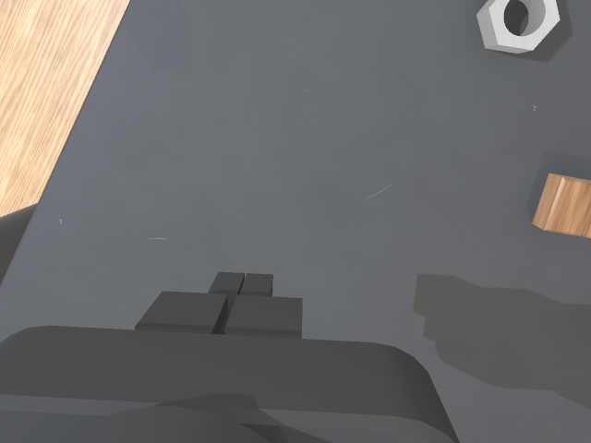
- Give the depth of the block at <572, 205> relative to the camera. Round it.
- 25 centimetres
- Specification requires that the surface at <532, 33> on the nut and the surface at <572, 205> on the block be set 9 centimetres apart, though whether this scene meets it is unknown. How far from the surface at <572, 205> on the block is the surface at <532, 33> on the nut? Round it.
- 10 centimetres
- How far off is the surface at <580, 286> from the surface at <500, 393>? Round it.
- 9 centimetres
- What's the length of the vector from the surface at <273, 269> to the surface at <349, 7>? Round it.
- 16 centimetres
